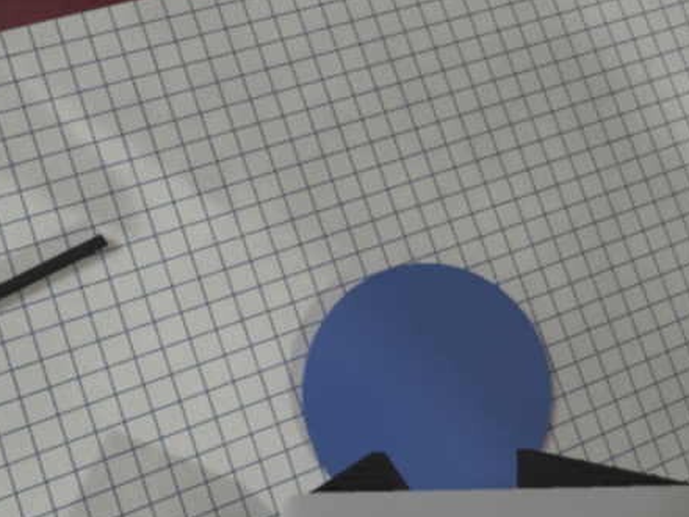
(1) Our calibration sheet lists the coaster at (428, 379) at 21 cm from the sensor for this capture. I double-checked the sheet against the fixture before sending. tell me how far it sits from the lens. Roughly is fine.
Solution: 21 cm
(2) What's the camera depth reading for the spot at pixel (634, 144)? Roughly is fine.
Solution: 24 cm
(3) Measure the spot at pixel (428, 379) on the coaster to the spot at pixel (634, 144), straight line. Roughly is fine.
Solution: 14 cm
